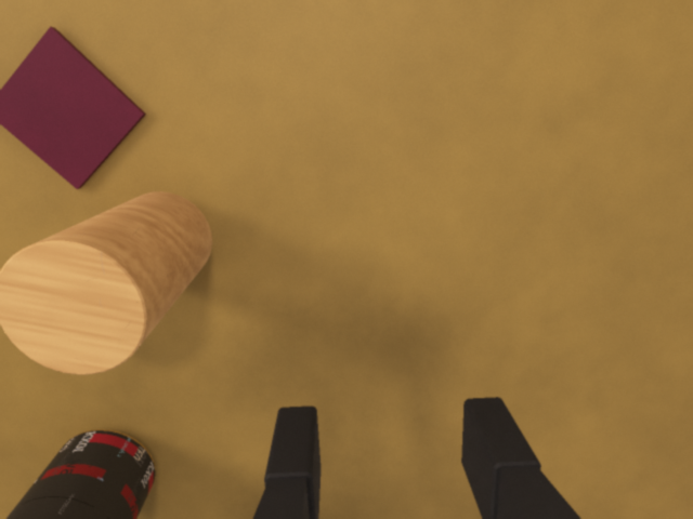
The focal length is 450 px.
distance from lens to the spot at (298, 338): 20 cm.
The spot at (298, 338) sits 20 cm from the camera.
